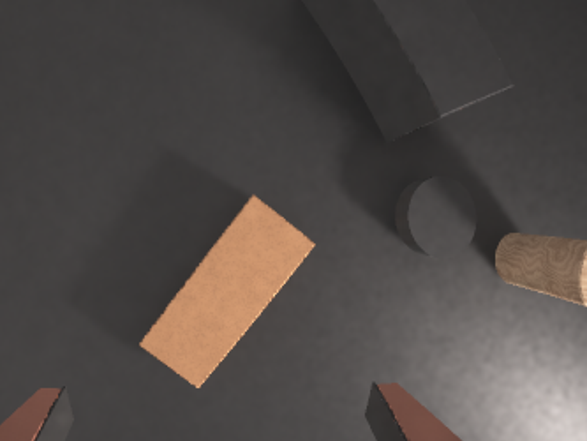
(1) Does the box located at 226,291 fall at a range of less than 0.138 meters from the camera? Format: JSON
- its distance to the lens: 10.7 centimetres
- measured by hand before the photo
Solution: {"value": true}
